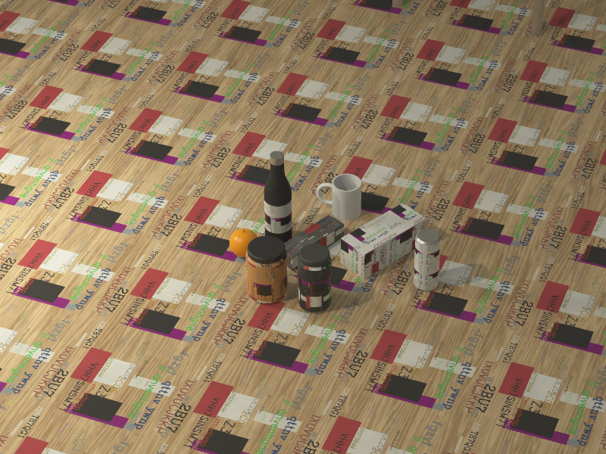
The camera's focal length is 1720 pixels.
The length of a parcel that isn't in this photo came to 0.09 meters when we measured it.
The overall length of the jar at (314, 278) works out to 0.15 meters.
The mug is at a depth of 3.82 meters.
